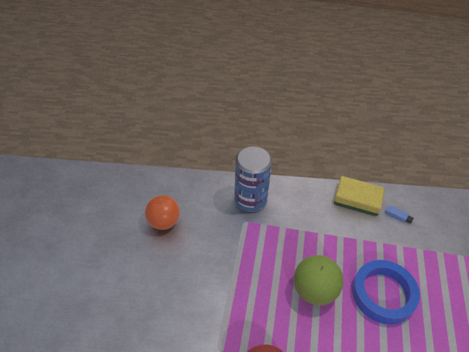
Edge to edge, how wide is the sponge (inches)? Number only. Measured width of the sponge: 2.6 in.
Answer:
2.6
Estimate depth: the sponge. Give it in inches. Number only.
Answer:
38.3
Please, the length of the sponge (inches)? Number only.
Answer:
3.9
